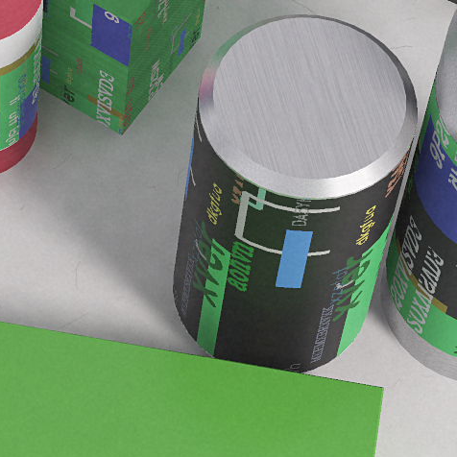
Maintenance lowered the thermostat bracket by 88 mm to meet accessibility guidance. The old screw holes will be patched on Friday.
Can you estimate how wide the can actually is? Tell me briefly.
Maybe 64 mm.

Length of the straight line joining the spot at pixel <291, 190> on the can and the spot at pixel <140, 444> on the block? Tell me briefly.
Straight line: 103 mm.

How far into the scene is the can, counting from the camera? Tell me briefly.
Roughly 820 mm.

